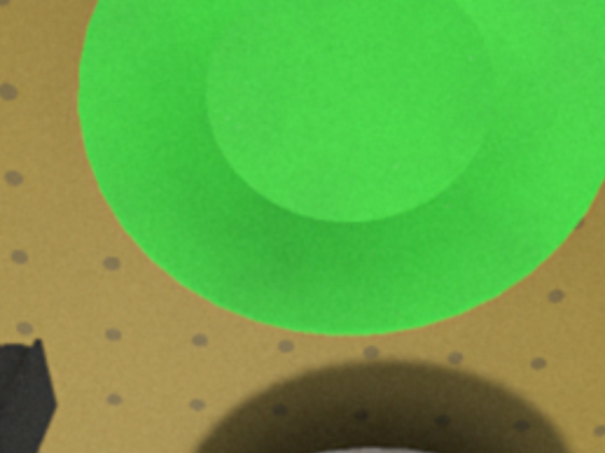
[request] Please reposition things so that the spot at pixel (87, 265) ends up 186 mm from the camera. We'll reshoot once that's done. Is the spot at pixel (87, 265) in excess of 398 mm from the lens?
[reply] no
